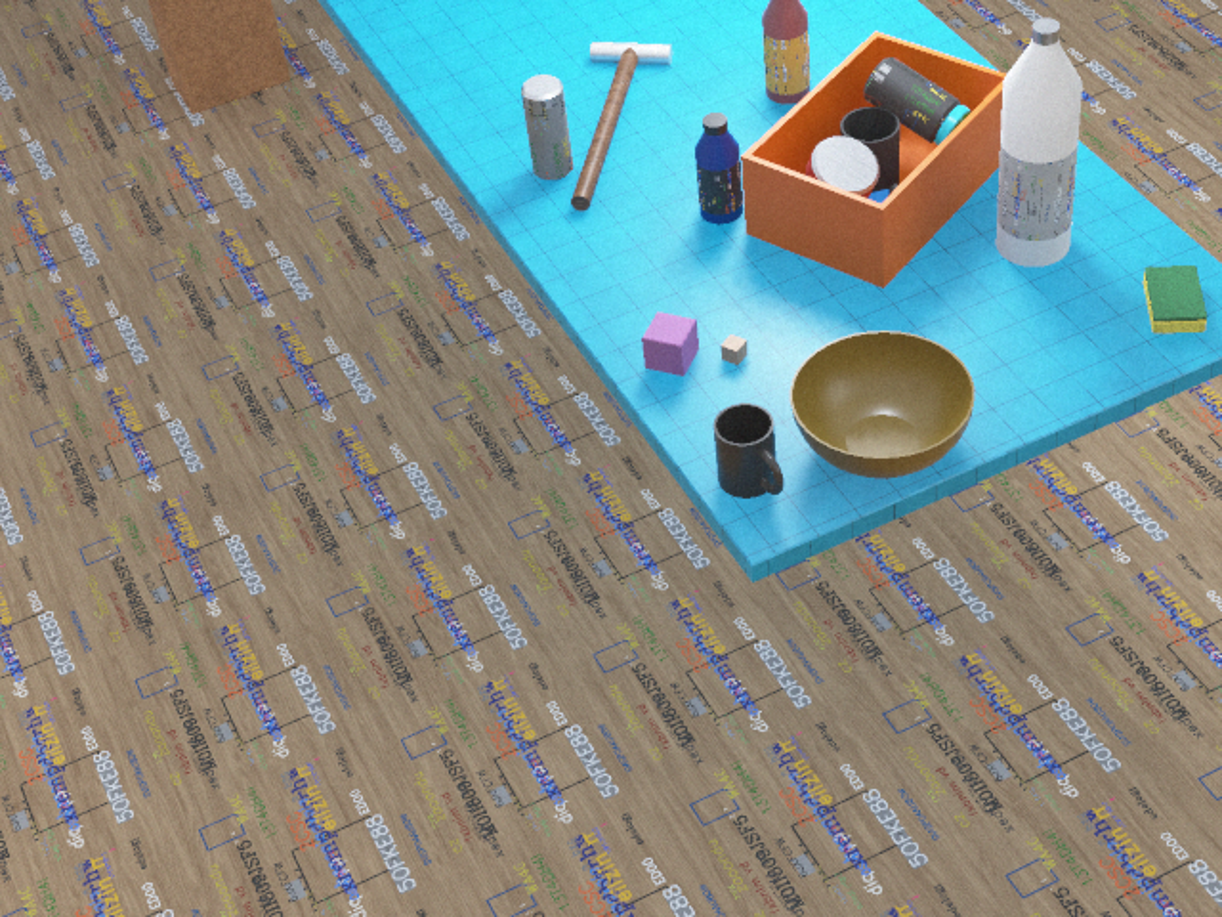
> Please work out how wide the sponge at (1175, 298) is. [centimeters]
approximately 6 cm
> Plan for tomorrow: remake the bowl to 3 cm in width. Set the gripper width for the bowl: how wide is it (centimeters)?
approximately 20 cm
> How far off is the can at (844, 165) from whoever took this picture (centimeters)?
approximately 251 cm
